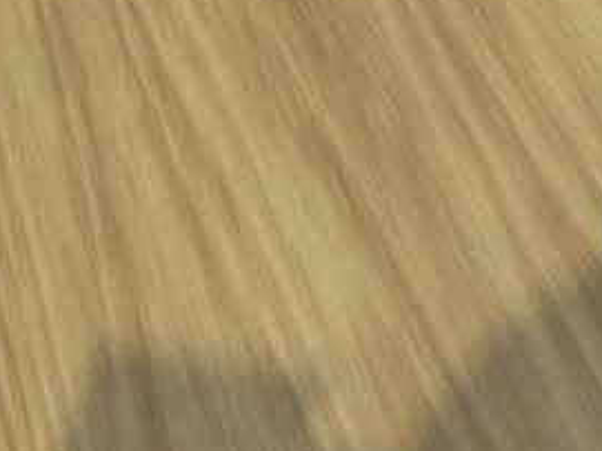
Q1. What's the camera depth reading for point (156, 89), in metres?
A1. 0.154 metres

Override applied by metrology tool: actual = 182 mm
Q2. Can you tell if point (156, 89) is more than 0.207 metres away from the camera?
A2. no

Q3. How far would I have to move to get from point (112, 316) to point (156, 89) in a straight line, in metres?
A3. 0.04 metres

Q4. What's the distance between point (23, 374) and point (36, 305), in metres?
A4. 0.011 metres

